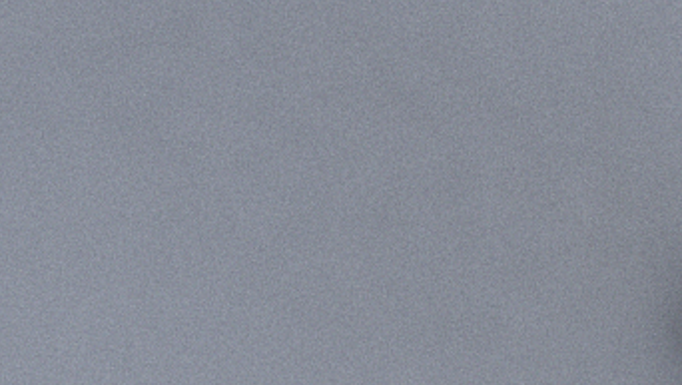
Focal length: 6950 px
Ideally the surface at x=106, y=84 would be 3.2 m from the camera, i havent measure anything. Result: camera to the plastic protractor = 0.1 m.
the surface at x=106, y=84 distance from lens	3.5 m.
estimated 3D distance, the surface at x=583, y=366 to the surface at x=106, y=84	0.3 m.
